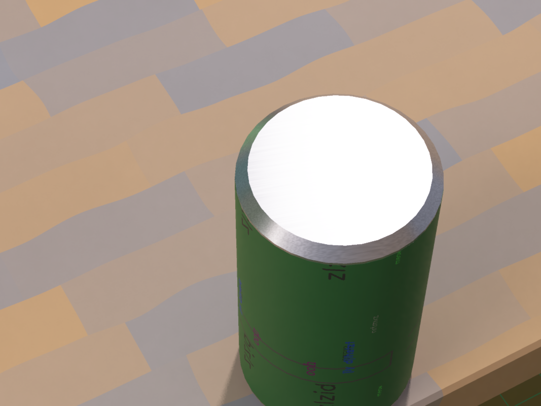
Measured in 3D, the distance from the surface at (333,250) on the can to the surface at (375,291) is 2.6 cm.
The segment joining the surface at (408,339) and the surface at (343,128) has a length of 8.5 cm.
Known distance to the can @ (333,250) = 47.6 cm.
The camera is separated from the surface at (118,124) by 66.5 cm.
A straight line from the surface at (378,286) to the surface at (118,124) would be 21.1 cm long.
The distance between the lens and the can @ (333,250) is 47.6 cm.
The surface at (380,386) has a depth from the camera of 55.7 cm.
